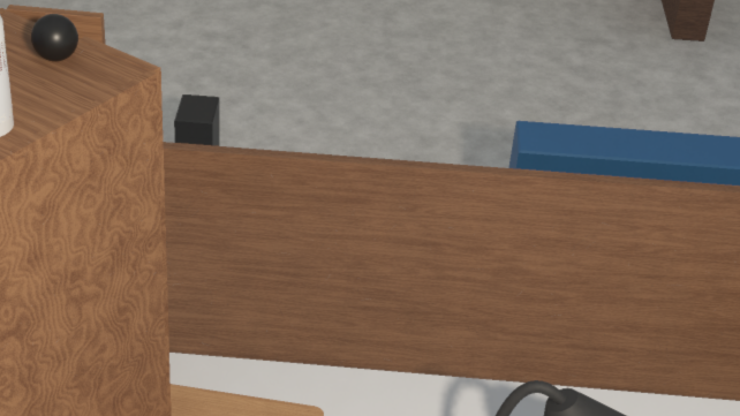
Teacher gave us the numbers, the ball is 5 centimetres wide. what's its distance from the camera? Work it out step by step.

True size = 5.0 cm (your figure)
Endpoints: (31, 38), (77, 38)
Size in the image = 77 - 31 = 46 px
Focal length ≈ 1360 px
Depth = focal length * true size / size in the image = 1360 * 5.0 / 46 = 147.8 cm
